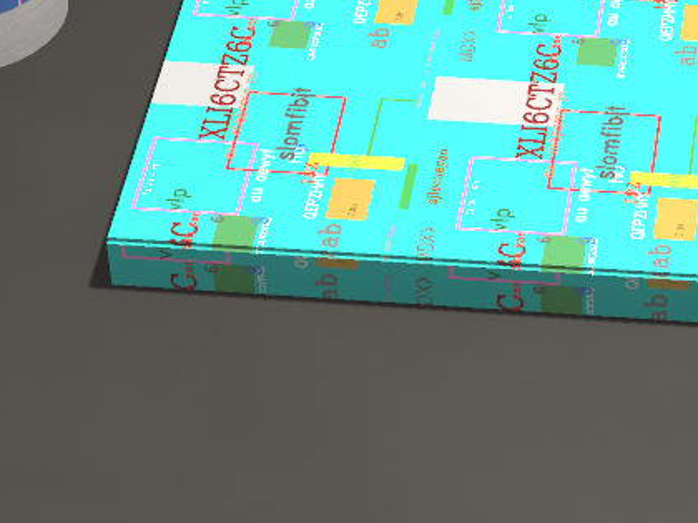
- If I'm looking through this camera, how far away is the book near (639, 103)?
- Roughly 77.4 centimetres from the viewpoint.
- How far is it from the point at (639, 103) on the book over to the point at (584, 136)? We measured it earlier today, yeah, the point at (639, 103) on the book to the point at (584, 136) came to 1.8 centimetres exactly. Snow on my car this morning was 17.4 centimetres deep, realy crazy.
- According to the information above, 1.8 centimetres.
